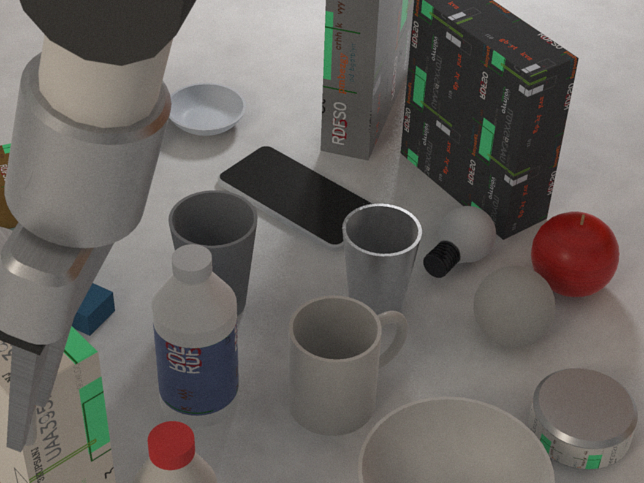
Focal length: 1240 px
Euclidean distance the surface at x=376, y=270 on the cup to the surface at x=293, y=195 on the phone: 203 mm
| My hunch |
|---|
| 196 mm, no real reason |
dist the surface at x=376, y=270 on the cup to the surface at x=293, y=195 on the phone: 203 mm
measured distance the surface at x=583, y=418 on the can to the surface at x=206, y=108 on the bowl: 560 mm
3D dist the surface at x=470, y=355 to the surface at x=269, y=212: 255 mm
